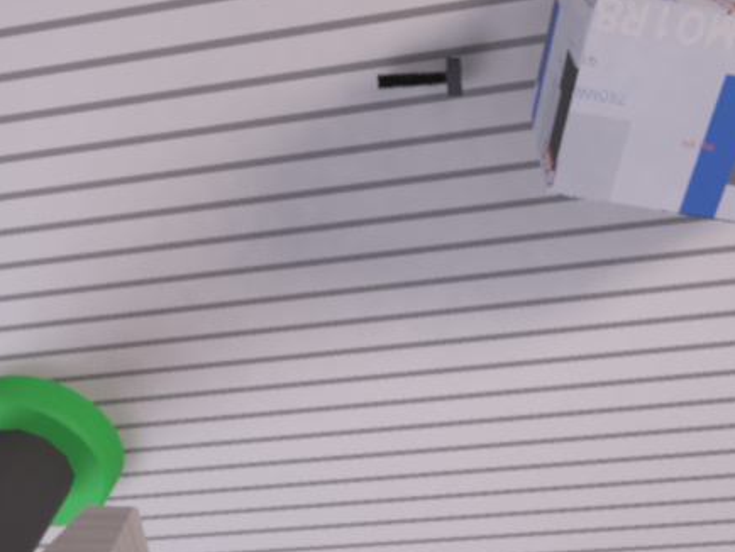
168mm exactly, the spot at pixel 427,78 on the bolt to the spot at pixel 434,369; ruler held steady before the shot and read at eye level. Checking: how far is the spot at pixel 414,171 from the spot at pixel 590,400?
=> 170mm
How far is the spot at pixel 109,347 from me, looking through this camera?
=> 468mm
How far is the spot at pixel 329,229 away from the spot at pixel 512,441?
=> 171mm
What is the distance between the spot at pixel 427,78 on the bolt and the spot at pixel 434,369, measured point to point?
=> 168mm
